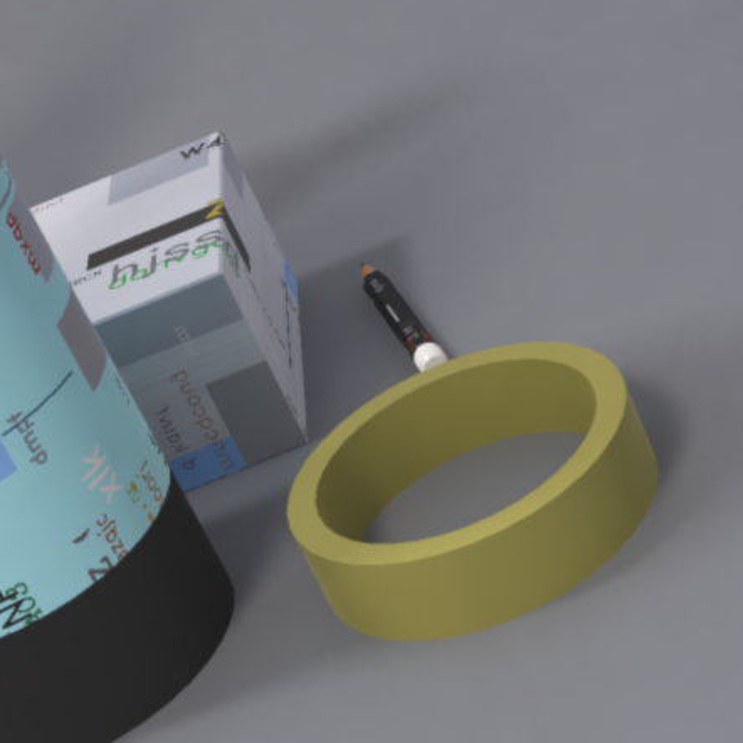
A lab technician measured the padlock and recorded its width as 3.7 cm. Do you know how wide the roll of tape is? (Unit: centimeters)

8.8 cm.

